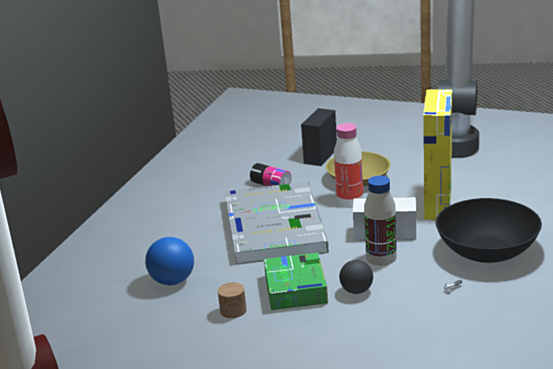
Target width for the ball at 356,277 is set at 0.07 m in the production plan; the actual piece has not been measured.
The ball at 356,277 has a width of 0.04 m.
